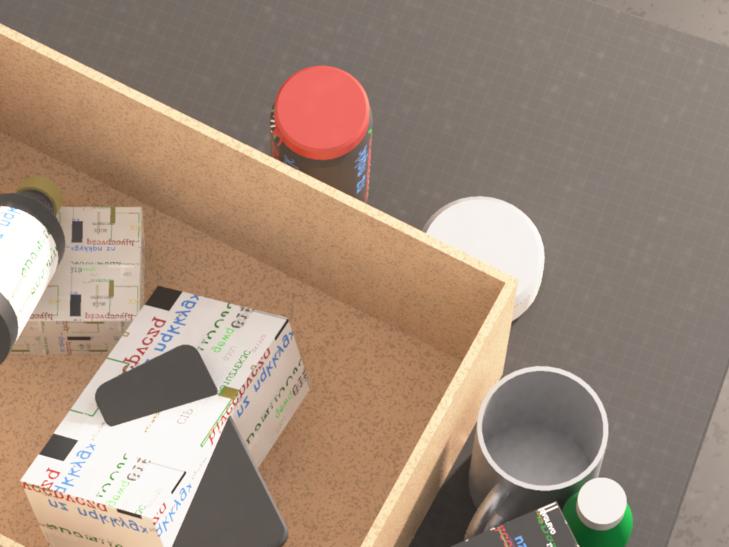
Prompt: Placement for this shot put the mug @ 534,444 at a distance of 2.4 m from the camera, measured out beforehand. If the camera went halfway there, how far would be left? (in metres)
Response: 1.2 m

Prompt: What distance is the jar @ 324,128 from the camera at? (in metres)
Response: 2.32 m

